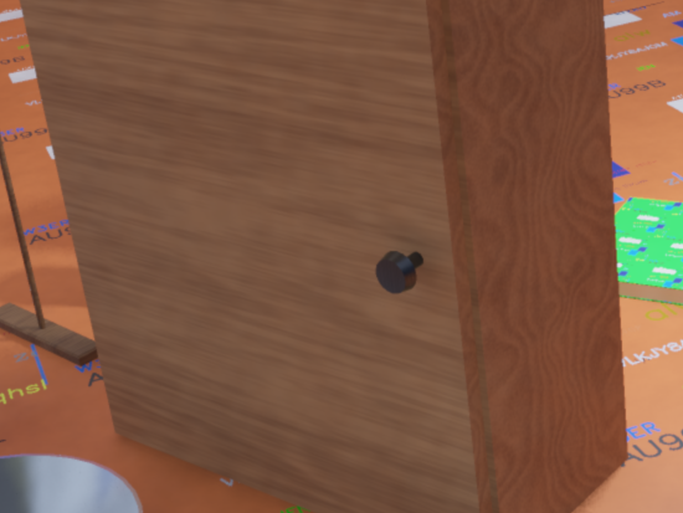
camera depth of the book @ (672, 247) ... 57.1 inches
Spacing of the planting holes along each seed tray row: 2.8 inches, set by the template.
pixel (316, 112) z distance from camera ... 38.5 inches
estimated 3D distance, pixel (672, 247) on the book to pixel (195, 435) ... 20.2 inches
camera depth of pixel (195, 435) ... 48.1 inches
